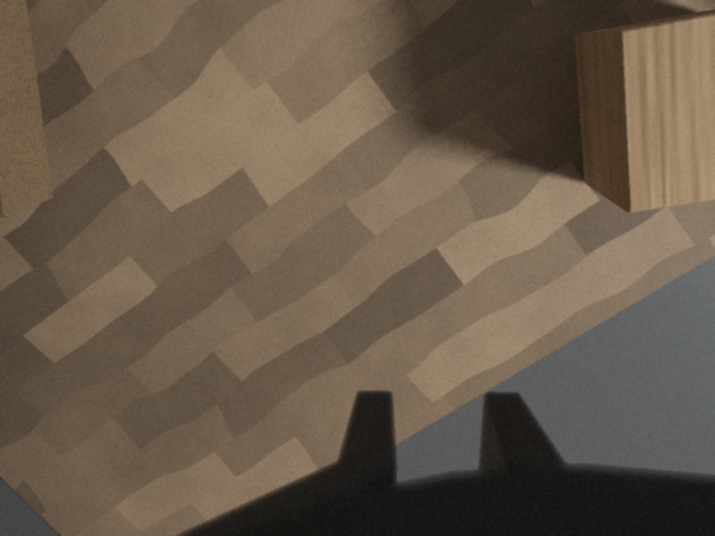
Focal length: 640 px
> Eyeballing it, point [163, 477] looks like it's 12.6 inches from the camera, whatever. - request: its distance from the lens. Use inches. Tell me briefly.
Measured from the camera, point [163, 477] is 9.9 inches away.
